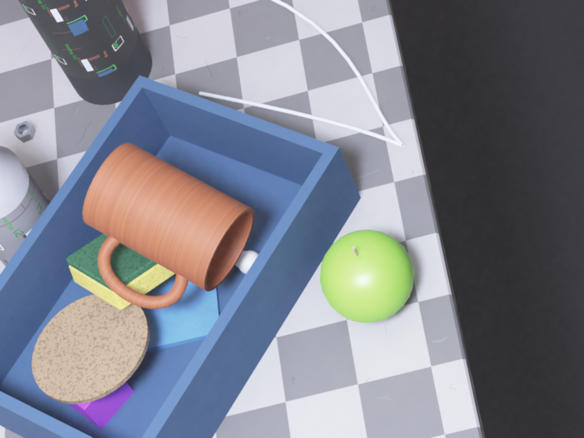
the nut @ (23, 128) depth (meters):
1.48
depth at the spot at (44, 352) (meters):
1.3
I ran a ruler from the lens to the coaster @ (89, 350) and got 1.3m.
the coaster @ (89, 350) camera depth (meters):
1.3
